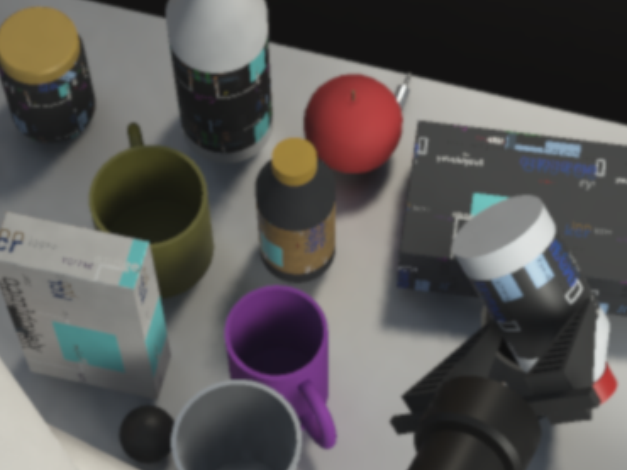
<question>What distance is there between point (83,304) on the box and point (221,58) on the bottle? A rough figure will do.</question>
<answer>approx. 20cm</answer>
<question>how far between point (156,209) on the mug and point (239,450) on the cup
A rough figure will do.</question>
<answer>approx. 20cm</answer>
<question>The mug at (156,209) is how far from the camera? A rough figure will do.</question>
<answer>approx. 134cm</answer>
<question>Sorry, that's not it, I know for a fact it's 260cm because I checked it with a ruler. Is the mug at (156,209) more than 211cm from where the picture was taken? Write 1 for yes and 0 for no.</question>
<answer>1</answer>
